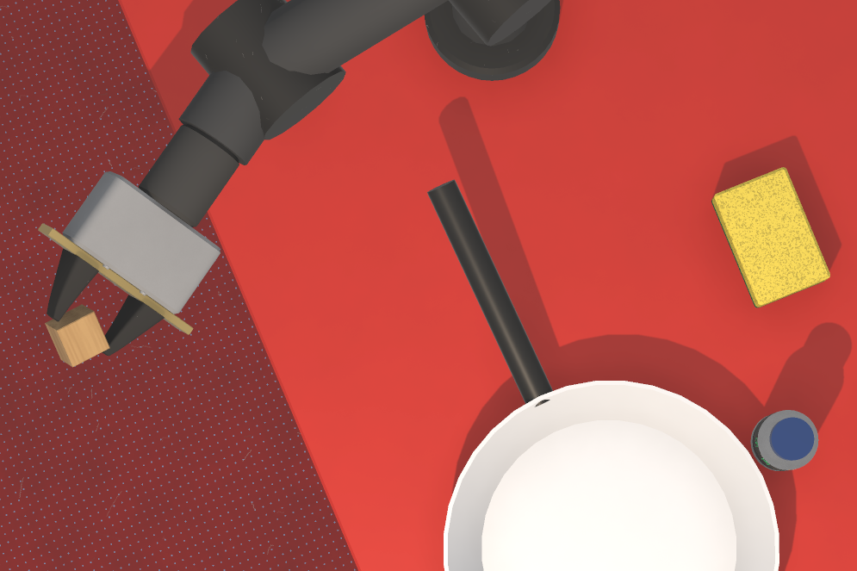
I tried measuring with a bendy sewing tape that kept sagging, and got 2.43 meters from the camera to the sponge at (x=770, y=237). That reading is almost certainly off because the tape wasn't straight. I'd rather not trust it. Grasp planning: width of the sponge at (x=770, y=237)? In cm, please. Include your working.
Depth ~ 192.9 cm
Edge pixels: (733, 252), (808, 221)
Span in pixels = sqrt((808 - 733)**2 + (252 - 221)**2) = 81 px
Focal length ~ 2650 px
Physical span = depth * span in pixels / focal length = 192.9 * 81 / 2650 = 5.9 cm
